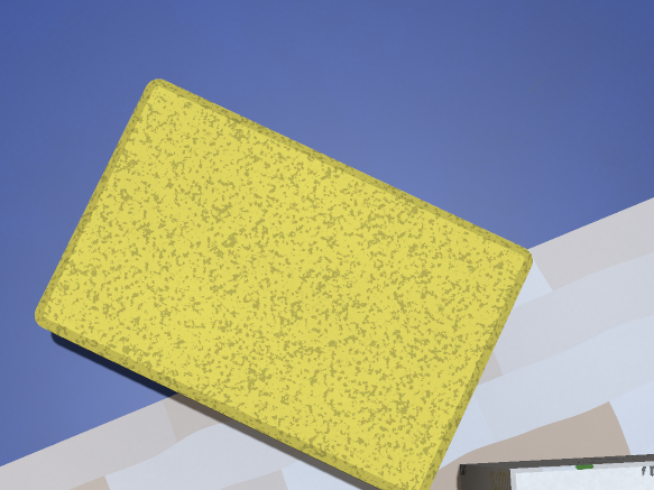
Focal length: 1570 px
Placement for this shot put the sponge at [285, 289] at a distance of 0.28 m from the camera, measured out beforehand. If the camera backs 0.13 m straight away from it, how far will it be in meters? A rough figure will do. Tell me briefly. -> It works out to 0.41 m.
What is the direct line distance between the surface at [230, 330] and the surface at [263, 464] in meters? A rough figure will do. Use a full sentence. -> The Euclidean distance from the surface at [230, 330] to the surface at [263, 464] measures 0.04 m.
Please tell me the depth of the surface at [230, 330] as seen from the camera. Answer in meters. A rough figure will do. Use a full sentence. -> Seen from the camera, the surface at [230, 330] lies at a depth of 0.28 m.
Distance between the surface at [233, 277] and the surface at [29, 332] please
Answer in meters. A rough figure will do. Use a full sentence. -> The vector from the surface at [233, 277] to the surface at [29, 332] has a length of 0.06 m.
